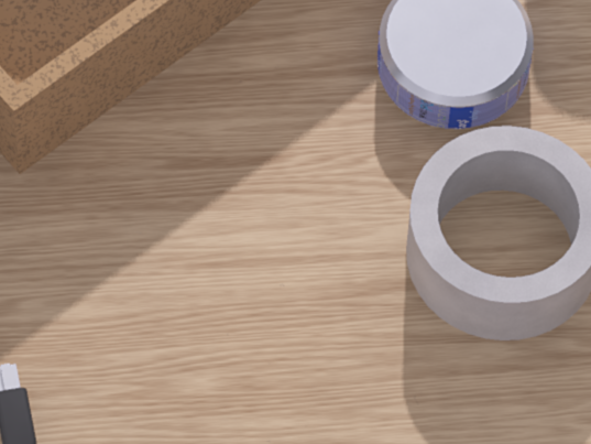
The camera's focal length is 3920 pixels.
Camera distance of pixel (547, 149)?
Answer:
2.12 m
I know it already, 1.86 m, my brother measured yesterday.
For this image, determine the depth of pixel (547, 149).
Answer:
1.86 m
